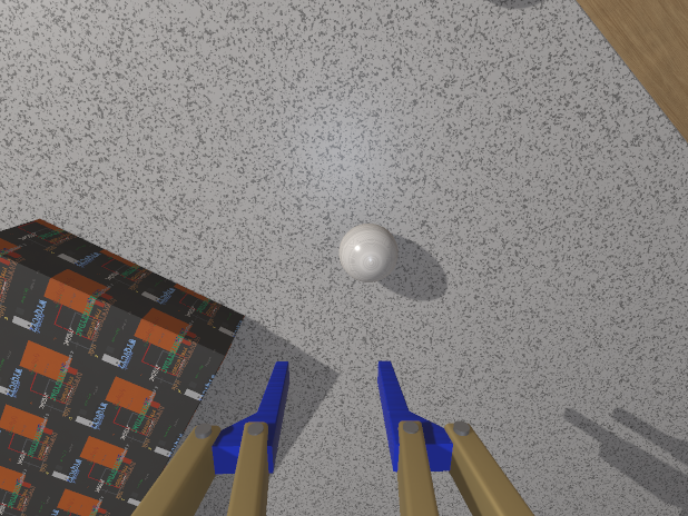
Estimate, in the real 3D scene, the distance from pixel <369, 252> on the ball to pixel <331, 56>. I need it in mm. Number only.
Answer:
133
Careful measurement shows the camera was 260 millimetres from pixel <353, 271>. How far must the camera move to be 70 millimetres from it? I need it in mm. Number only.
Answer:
190
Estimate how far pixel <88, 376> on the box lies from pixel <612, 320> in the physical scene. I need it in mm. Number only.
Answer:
403
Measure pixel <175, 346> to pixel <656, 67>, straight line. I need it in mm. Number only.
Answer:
1448
